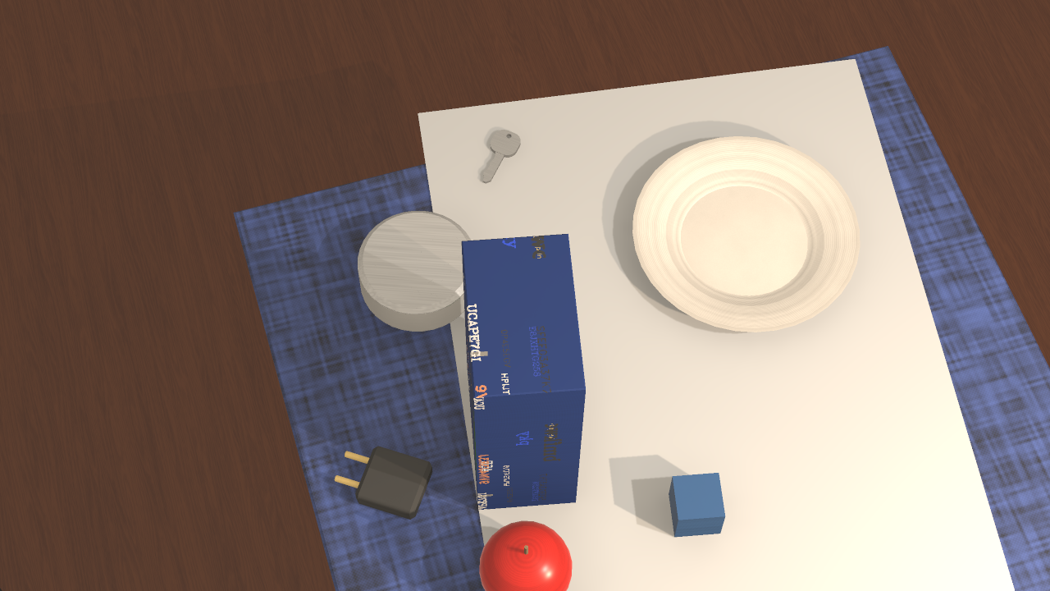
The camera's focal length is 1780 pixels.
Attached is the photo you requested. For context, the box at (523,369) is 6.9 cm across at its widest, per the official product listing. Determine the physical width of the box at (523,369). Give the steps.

True span: about 6.9 cm, as given
No estimate is needed, so the answer is 6.9 cm.
